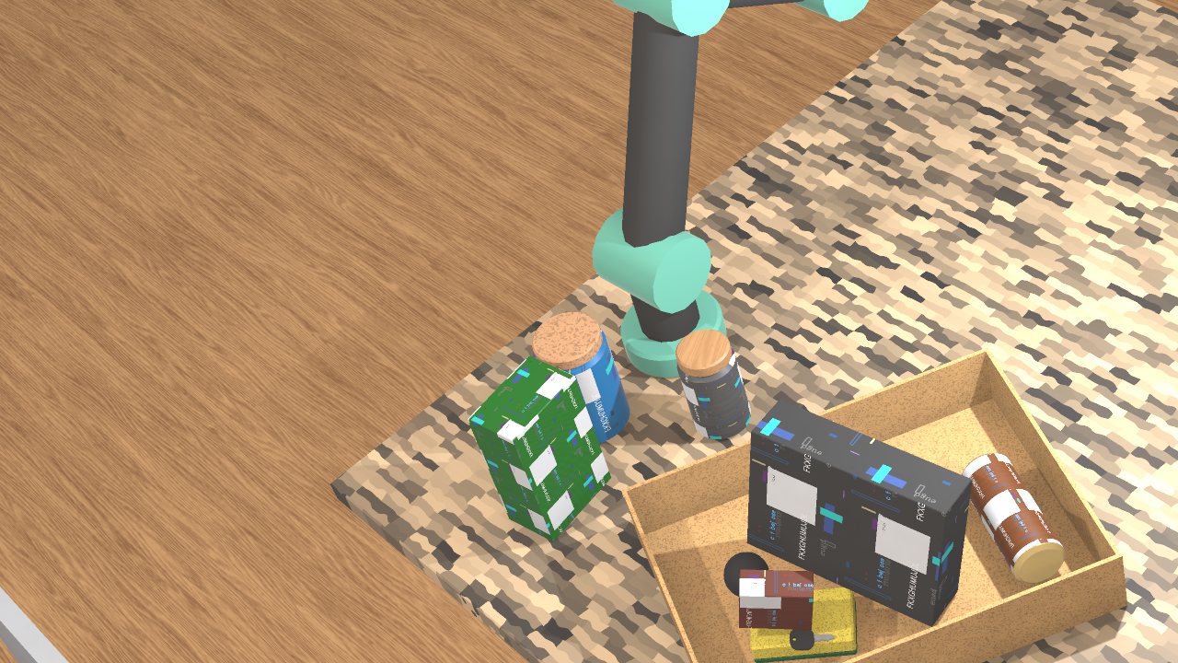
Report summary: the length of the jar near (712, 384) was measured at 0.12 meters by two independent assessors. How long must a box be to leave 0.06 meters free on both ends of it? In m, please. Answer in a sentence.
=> That would be 0.24 meters.
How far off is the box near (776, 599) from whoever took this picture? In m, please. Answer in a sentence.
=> The camera is 1.92 meters from the box near (776, 599).
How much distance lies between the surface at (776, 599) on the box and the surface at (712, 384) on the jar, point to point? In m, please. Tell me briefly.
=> Straight line: 0.29 meters.
